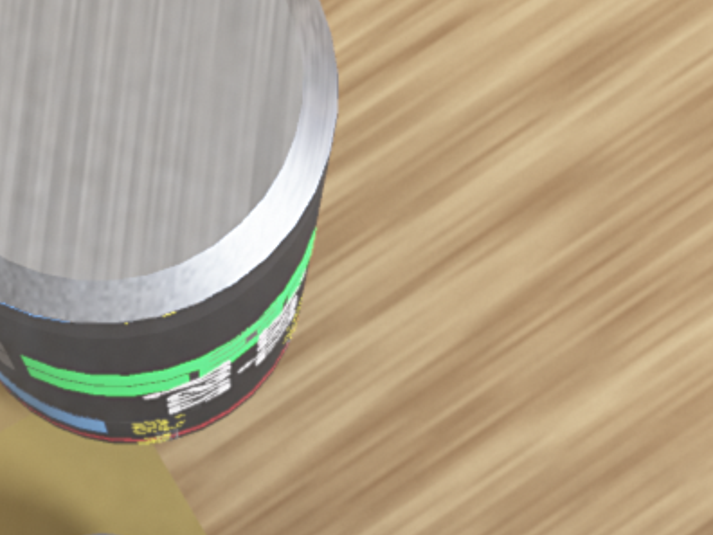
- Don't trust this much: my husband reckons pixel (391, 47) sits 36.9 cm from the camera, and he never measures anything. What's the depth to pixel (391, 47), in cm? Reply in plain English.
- It's about 45.5 cm away.
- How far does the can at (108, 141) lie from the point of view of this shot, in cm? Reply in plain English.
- Roughly 31.1 cm.
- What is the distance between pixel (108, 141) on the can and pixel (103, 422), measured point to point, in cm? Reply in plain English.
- Around 10.3 cm.
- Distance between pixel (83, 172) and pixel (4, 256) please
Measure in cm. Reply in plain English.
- About 1.3 cm apart.
